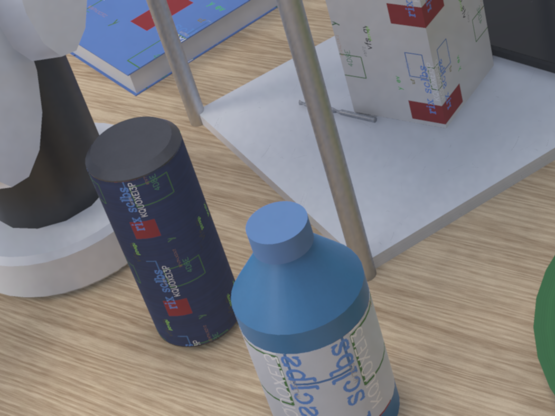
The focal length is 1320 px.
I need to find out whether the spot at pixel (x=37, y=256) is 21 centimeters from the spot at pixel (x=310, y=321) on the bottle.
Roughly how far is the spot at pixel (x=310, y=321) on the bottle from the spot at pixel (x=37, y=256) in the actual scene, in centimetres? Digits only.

25.3

